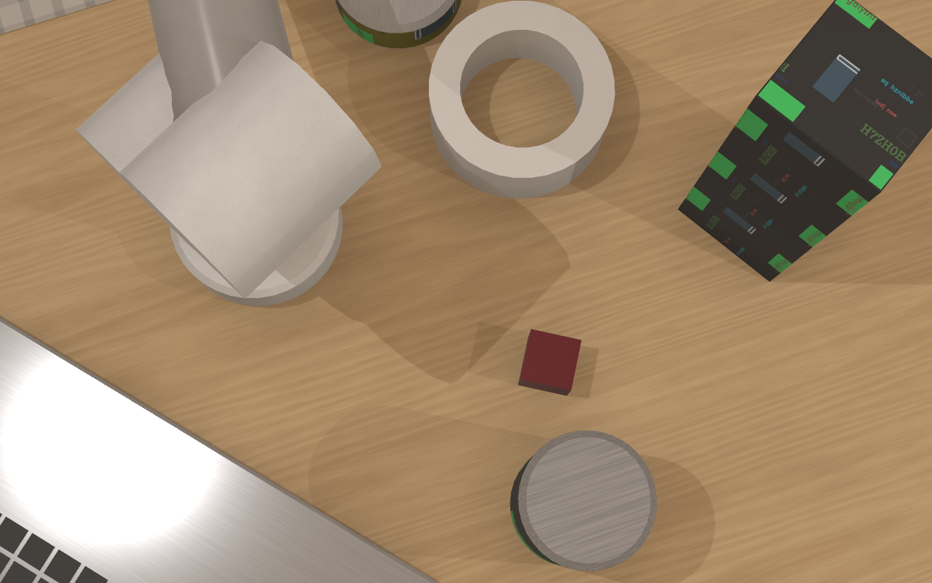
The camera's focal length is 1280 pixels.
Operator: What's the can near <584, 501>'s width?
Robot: 7.6 cm
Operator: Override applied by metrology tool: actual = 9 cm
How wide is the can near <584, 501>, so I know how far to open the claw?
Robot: 9 cm
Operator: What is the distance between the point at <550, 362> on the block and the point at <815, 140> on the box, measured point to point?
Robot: 27.6 cm
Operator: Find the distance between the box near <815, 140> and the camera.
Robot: 71.9 cm
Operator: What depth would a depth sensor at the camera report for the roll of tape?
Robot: 96.3 cm
